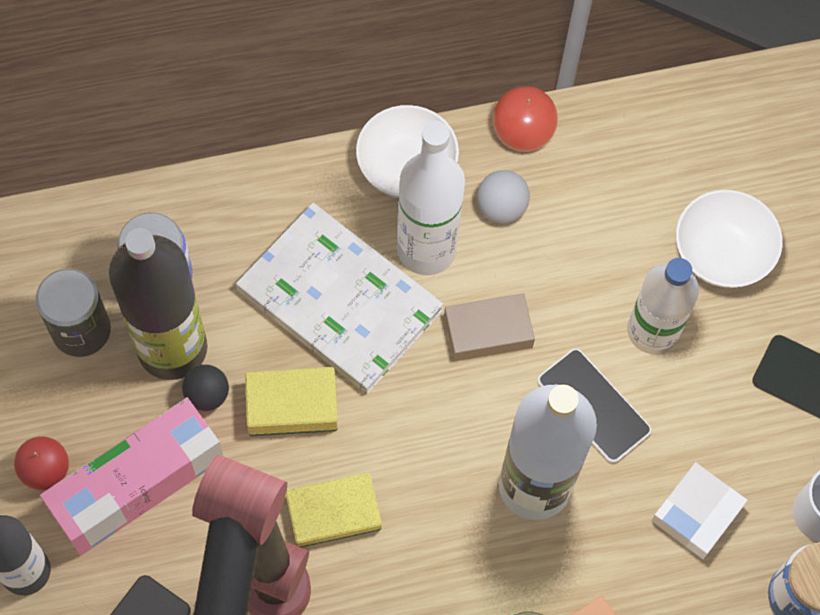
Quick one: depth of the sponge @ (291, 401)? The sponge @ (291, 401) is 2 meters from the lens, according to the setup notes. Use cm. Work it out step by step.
Depth = 200.0 cm (as stated)
Answer: 200.0 cm
